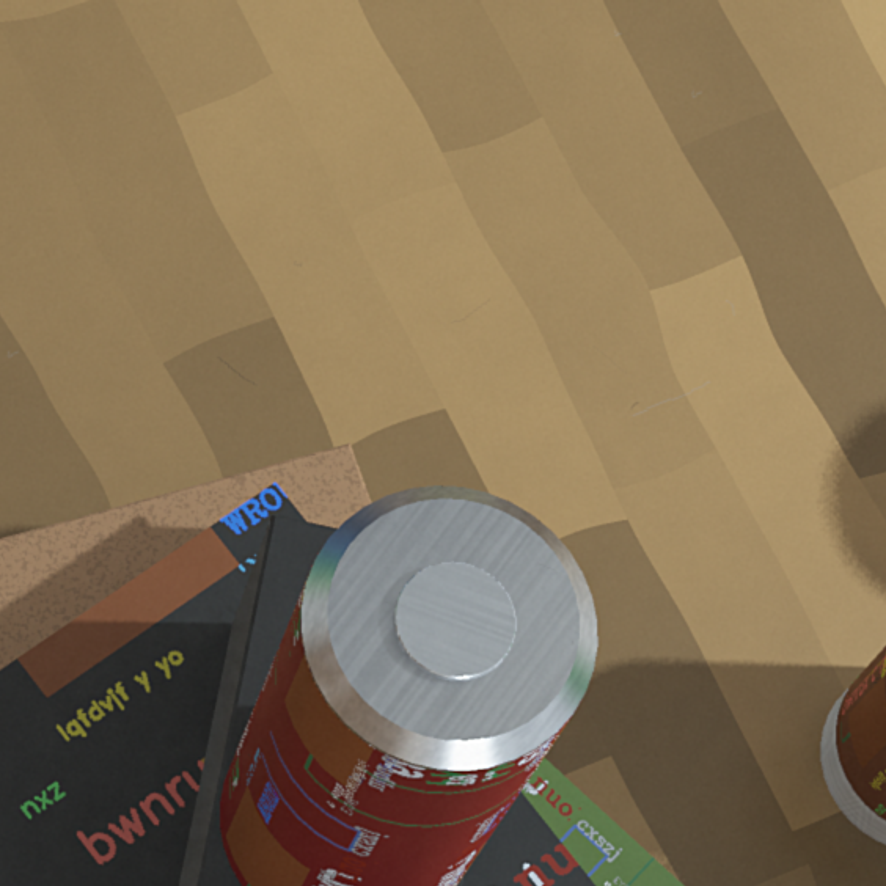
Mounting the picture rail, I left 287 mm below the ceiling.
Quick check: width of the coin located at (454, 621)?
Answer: 21 mm
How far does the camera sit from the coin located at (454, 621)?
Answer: 646 mm
